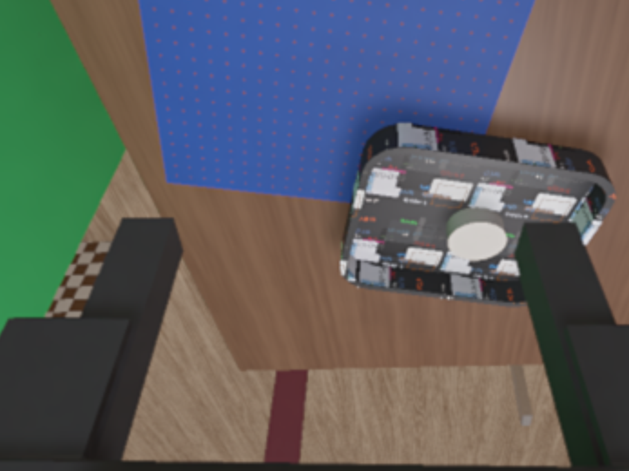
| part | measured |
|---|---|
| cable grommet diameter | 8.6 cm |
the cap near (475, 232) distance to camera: 46 cm
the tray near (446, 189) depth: 45 cm
